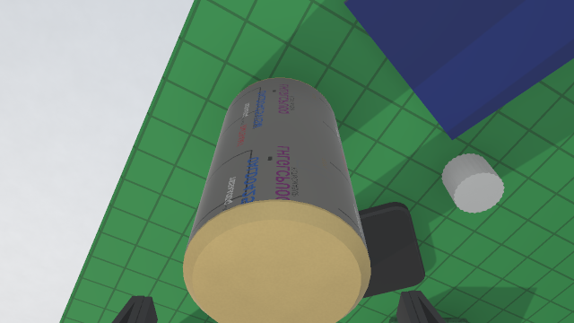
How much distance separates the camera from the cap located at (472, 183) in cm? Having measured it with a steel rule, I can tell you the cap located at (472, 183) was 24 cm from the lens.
24 cm
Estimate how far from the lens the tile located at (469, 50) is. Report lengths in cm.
21.9 cm
